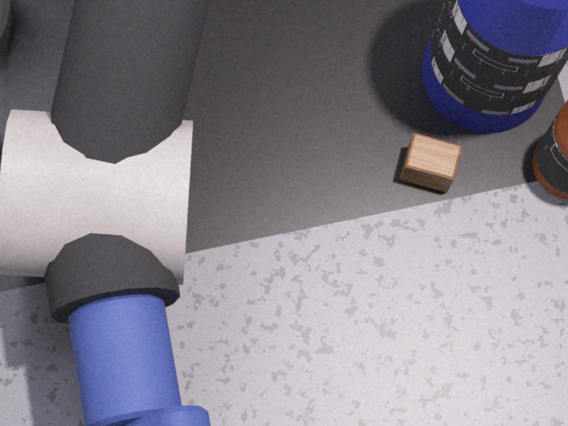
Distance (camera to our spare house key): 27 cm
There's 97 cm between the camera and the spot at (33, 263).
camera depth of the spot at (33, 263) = 97 cm
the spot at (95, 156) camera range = 96 cm
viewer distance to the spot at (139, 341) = 95 cm
